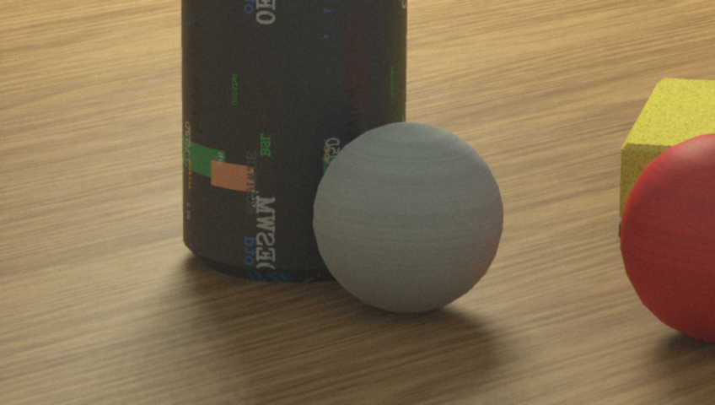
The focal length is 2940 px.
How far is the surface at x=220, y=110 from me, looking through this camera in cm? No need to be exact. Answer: 90
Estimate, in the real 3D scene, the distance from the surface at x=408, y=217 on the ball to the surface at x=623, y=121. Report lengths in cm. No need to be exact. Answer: 29
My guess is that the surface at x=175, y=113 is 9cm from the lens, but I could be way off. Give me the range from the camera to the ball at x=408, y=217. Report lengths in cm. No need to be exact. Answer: 85
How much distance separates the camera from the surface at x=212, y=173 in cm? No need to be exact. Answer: 90
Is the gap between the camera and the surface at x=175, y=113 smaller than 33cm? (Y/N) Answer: N
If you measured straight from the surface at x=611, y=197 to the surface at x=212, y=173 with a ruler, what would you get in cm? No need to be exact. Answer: 17
